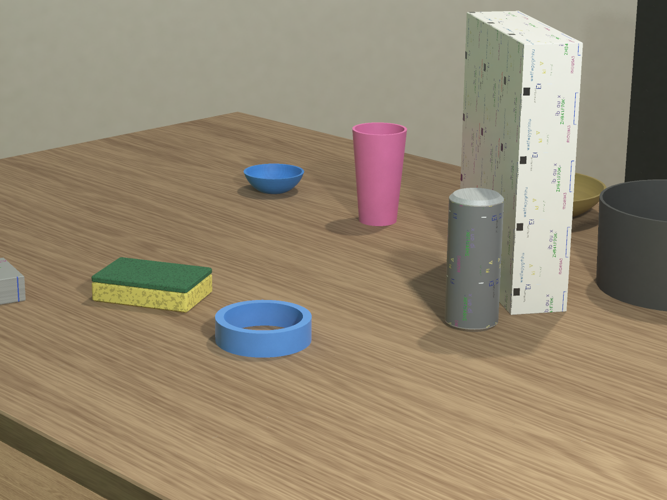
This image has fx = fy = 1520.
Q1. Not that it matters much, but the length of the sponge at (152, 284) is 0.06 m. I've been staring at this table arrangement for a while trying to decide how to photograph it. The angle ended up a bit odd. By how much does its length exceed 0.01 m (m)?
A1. 0.05 m

